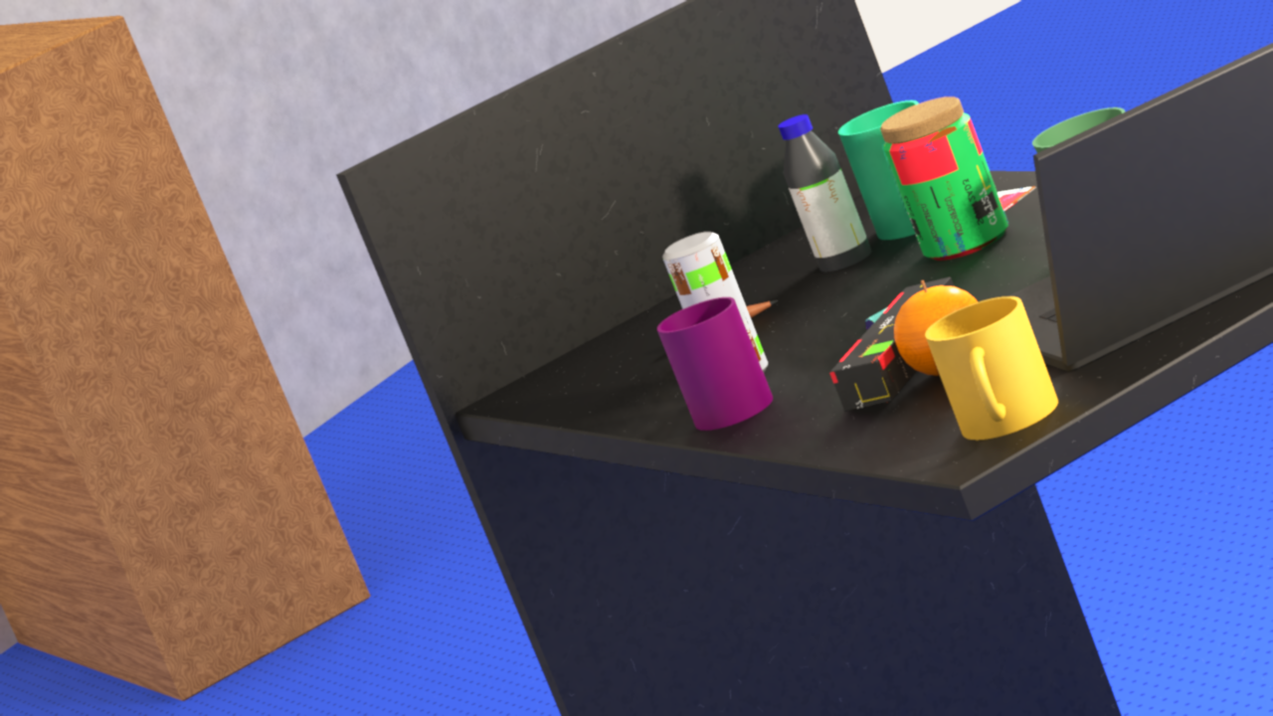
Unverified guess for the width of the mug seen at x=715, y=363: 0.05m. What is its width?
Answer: Roughly 0.07m
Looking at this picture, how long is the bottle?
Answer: Roughly 0.15m
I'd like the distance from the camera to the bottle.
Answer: Roughly 3.54m
